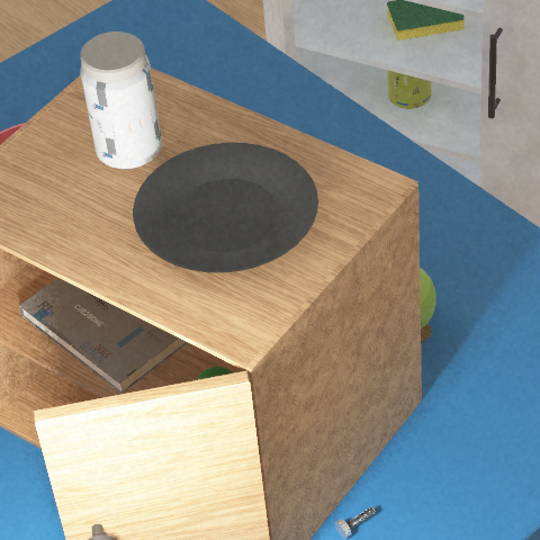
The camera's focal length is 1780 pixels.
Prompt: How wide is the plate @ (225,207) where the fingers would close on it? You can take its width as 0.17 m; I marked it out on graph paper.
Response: 0.17 m

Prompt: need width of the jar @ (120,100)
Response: 0.06 m

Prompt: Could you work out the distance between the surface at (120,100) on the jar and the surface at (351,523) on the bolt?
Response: 0.49 m

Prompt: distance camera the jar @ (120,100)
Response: 1.63 m

